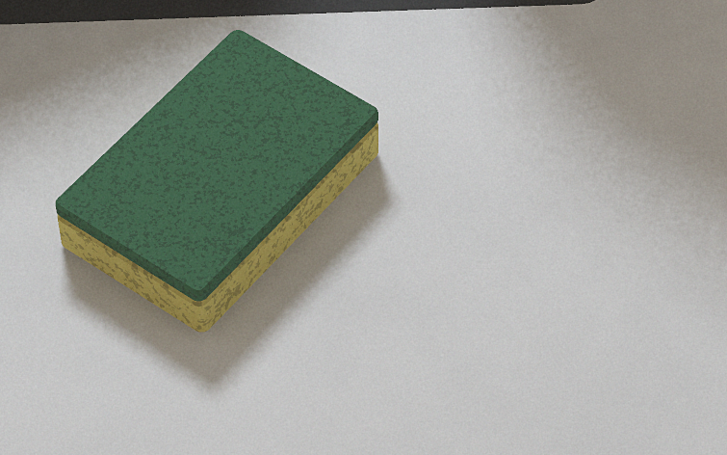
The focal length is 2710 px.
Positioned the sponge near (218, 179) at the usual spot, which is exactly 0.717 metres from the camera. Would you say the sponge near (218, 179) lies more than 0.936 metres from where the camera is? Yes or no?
No

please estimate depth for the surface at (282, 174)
Depth: 0.718 metres.

